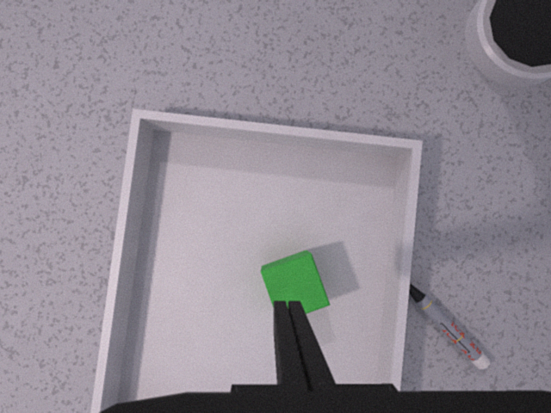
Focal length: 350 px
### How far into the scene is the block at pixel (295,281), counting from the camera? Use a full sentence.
The distance between the lens and the block at pixel (295,281) is 245 mm.

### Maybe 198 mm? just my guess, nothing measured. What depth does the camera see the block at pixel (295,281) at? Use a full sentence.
Relative to the camera, the block at pixel (295,281) sits at a depth of 245 mm.

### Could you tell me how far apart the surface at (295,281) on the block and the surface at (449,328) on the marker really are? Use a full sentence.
From the surface at (295,281) on the block to the surface at (449,328) on the marker it is 133 mm.

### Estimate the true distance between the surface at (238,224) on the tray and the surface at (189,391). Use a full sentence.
The distance from the surface at (238,224) on the tray to the surface at (189,391) is 140 mm.

